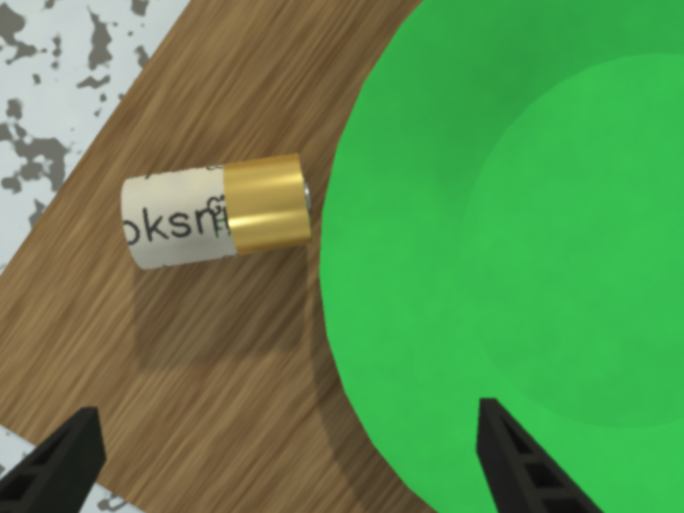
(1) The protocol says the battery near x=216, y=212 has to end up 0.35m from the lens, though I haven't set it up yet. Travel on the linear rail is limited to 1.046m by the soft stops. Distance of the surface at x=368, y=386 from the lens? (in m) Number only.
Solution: 0.217
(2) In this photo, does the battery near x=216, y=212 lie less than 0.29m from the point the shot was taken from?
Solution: Yes.
